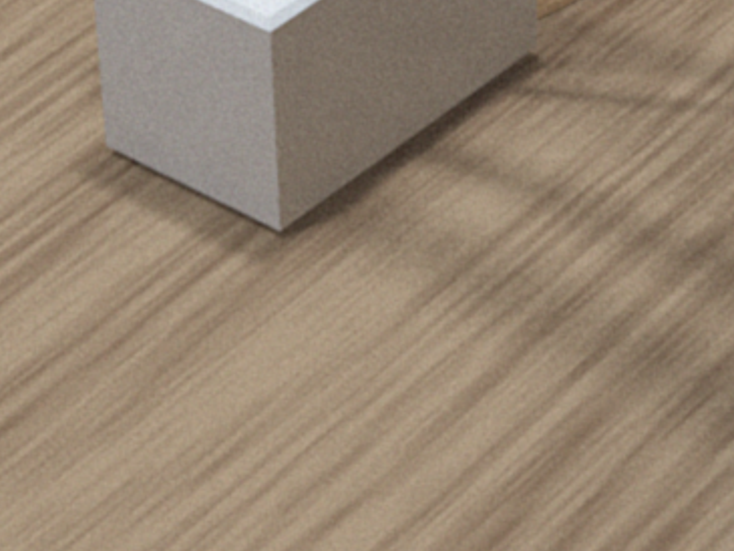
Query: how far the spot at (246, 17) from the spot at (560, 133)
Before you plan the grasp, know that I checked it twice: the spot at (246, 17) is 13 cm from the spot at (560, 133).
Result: It comes to 13 cm.
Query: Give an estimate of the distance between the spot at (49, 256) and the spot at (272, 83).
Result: Straight line: 9.1 cm.
